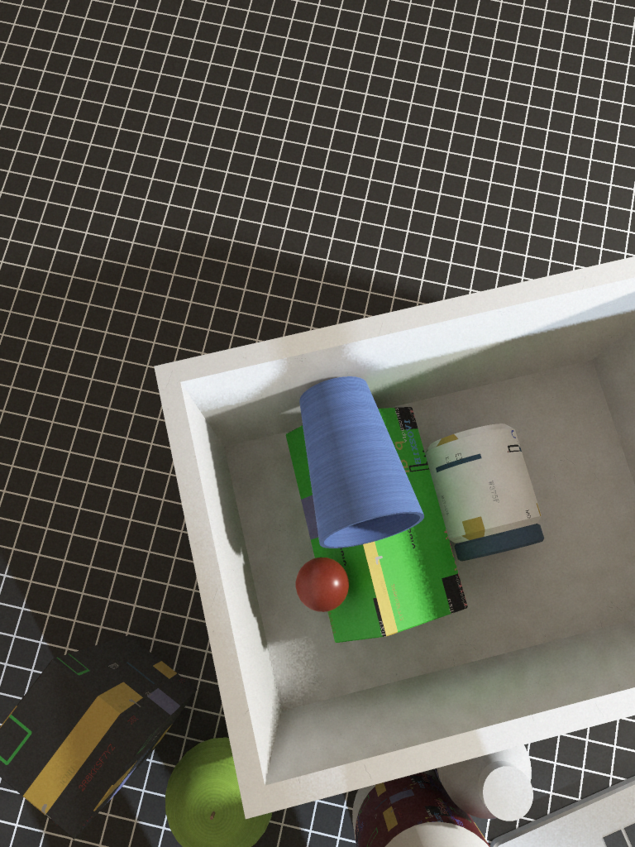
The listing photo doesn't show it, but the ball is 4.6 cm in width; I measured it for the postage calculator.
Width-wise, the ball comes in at 4.6 cm.
